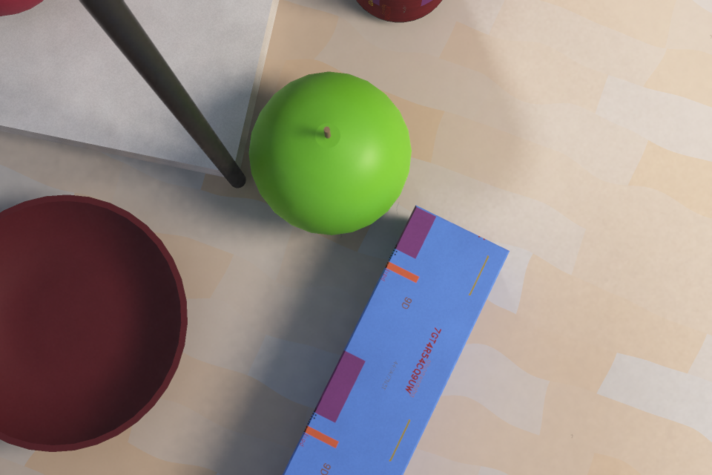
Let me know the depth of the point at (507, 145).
Approximately 0.409 m.
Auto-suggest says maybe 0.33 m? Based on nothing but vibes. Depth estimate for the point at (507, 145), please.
Approximately 0.409 m.
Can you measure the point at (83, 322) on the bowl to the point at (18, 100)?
Approximately 0.113 m.
